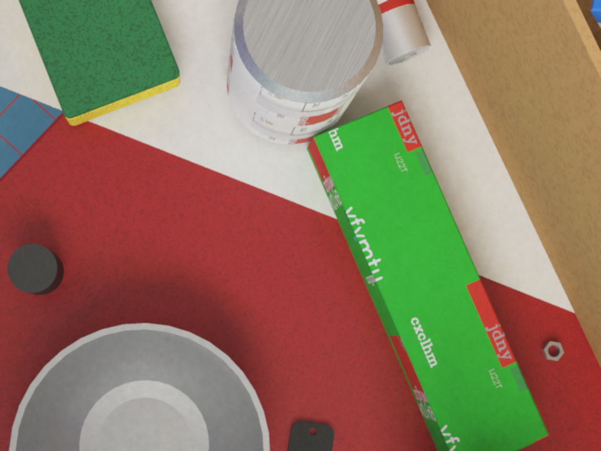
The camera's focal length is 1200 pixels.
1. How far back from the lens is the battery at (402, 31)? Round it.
Around 62 centimeters.
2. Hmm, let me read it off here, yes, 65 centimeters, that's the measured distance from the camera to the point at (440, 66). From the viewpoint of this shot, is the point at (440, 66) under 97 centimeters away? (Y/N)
Y
